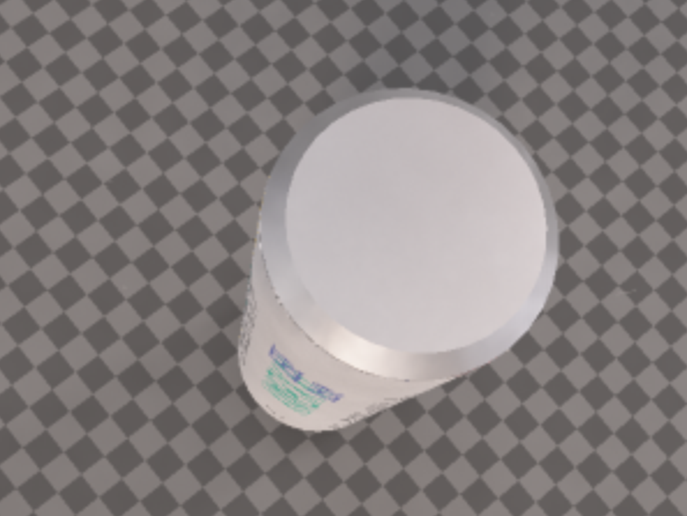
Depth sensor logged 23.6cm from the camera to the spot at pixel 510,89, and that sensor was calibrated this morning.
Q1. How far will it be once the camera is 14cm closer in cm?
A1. That would be 9.6cm.

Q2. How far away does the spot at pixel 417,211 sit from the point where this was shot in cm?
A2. The depth of the spot at pixel 417,211 is 10.4cm.

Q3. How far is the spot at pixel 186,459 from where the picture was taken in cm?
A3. In camera coordinates, the spot at pixel 186,459 has a depth of 19cm.

